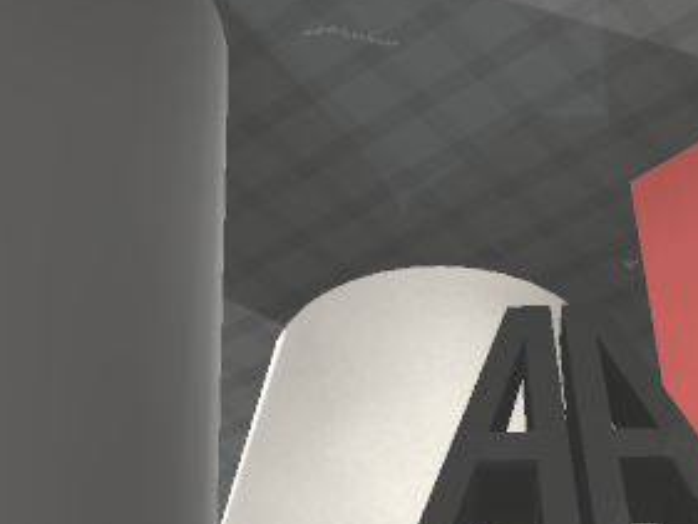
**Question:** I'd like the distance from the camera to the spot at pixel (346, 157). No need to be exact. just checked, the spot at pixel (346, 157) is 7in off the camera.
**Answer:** The spot at pixel (346, 157) is at a depth of 7in.

